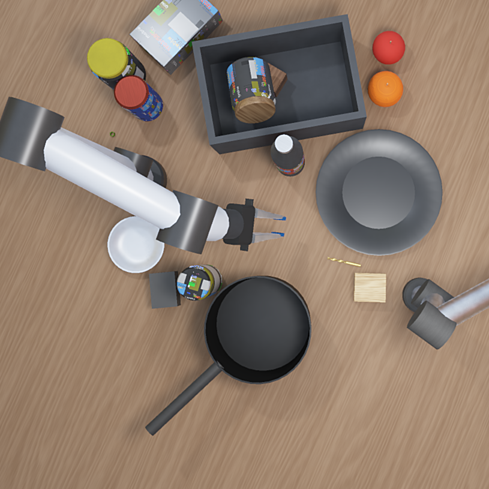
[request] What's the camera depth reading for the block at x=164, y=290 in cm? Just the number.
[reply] 133
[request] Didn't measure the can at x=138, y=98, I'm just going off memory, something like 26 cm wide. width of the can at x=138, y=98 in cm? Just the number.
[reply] 6
